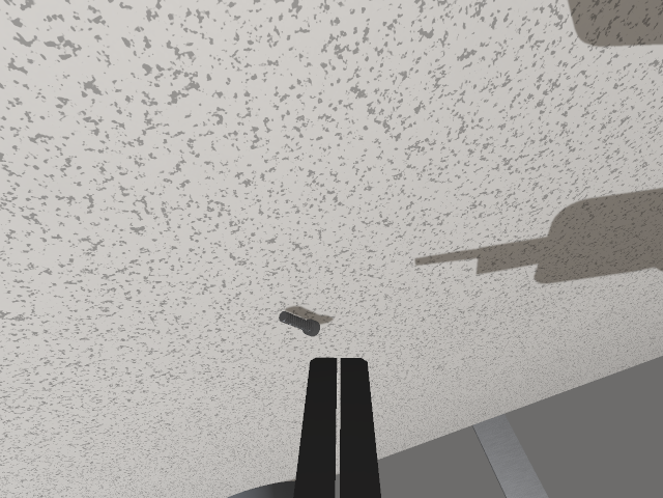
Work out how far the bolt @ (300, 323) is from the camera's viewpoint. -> Approx. 13.9 cm.
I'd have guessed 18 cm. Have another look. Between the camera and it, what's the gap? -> Approx. 13.9 cm.
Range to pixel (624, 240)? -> Approx. 16.7 cm.
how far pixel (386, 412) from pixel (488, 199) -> Approx. 21.8 cm.
